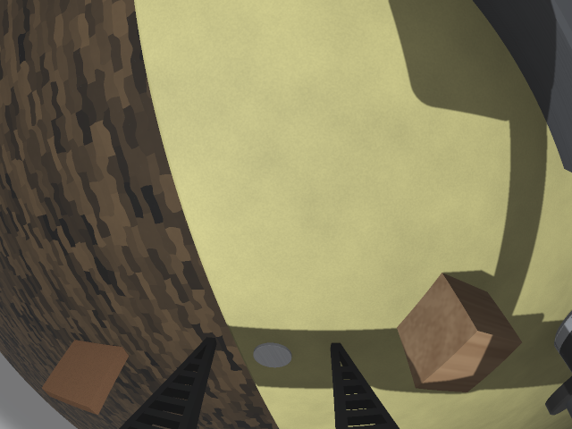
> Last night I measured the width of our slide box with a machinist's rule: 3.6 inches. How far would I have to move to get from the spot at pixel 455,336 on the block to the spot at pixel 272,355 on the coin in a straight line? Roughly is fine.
3 inches
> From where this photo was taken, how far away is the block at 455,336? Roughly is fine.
Depth: 3 inches.
